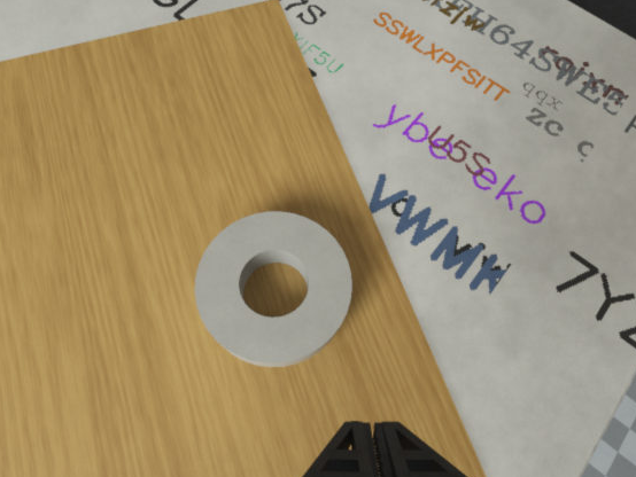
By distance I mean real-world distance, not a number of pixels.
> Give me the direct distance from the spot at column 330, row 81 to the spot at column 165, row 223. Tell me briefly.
roughly 0.128 m
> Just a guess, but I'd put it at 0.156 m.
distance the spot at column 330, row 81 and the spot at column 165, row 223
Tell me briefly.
Roughly 0.128 m in a straight line.
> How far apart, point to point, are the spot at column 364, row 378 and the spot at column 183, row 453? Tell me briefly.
About 0.087 m apart.
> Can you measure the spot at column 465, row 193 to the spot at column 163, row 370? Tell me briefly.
My estimate is 0.18 m.
